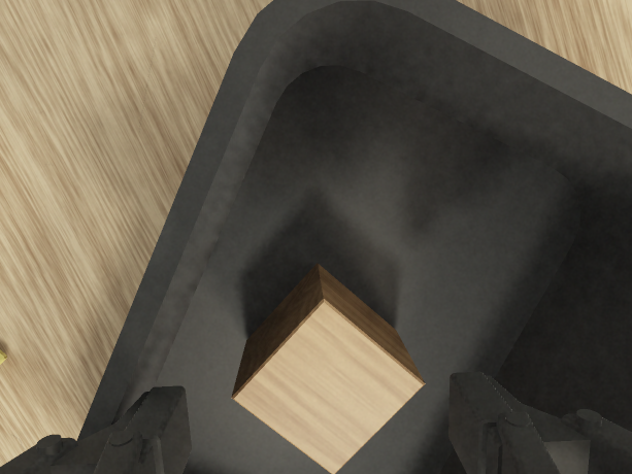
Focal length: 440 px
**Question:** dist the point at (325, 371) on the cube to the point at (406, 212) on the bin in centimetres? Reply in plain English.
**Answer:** Just about 7 centimetres.

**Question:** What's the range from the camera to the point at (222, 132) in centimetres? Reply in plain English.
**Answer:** Roughly 9.3 centimetres.

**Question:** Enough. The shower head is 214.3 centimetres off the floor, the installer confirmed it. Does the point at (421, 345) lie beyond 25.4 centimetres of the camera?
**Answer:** nope

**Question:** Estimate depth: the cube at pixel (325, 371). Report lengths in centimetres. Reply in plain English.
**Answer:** Close to 13.6 centimetres.

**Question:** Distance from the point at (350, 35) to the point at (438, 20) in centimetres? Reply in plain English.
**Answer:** 3.2 centimetres or so.

